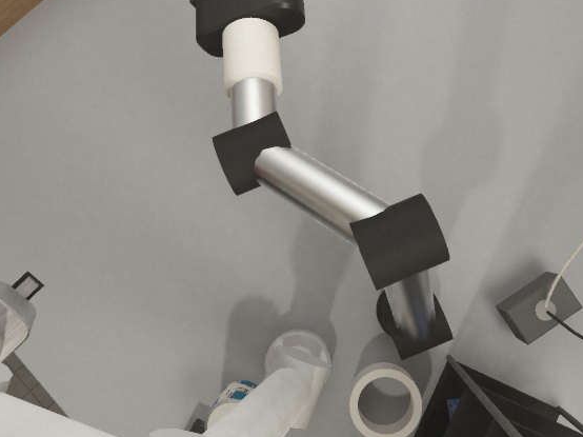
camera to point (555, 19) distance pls Roughly 41.9 inches.
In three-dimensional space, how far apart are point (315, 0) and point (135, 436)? Roughly 26.5 inches.
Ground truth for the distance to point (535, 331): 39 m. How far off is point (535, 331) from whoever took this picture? I think there's been a mix-up: it looks like 39.1 inches, not 39 m.
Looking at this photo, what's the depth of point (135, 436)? Roughly 43.1 inches.
